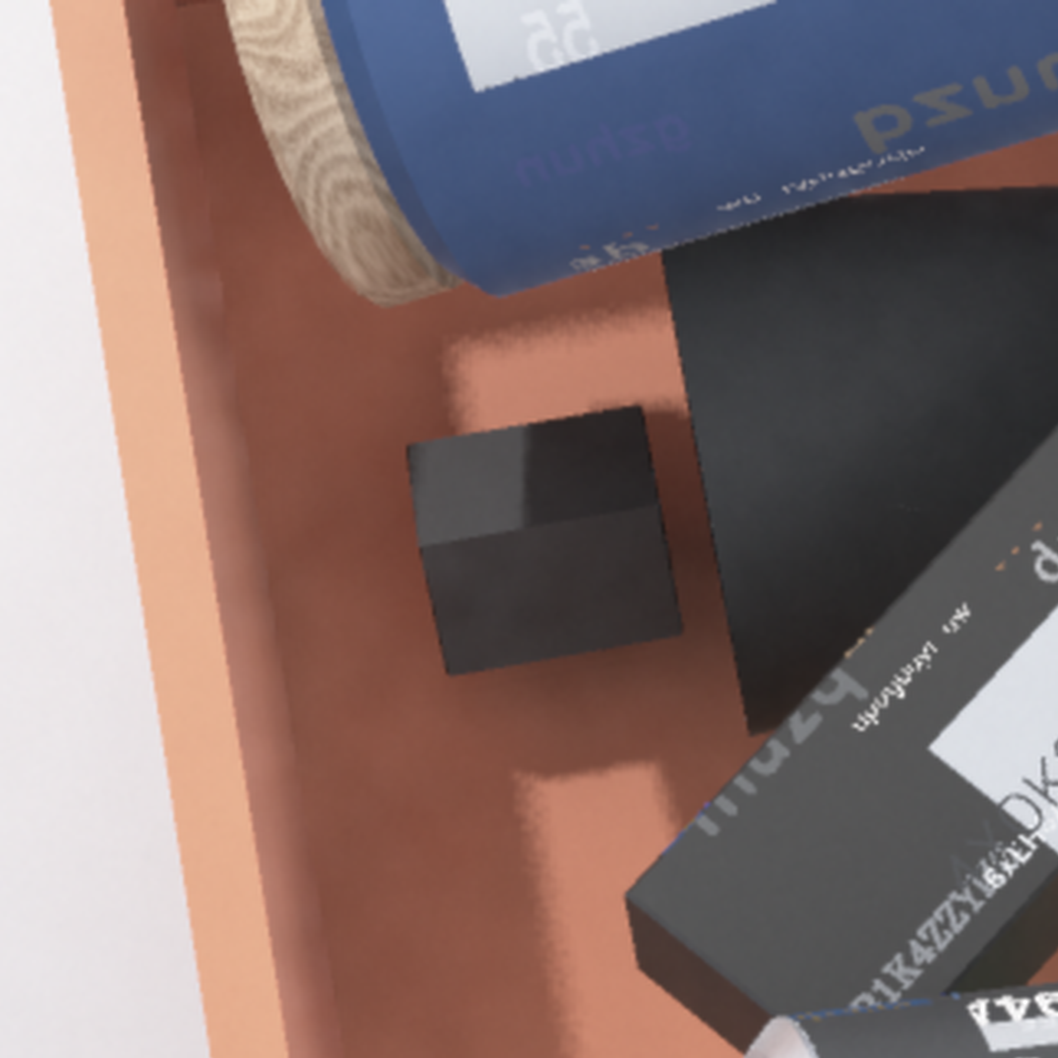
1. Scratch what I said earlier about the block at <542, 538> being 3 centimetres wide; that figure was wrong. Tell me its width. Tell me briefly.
4 centimetres
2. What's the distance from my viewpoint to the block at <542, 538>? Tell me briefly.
Depth: 108 centimetres.
